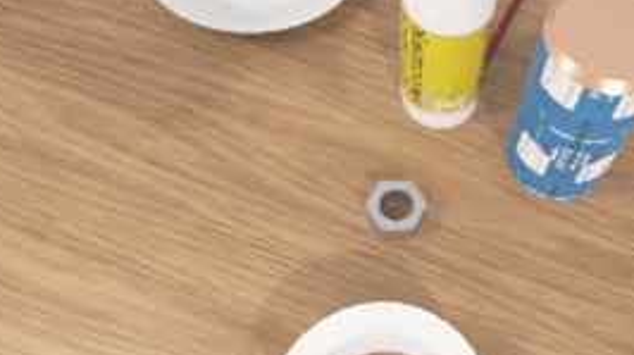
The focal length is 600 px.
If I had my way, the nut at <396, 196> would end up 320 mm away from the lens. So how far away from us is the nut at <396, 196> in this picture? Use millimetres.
368
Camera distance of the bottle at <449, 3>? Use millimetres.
300
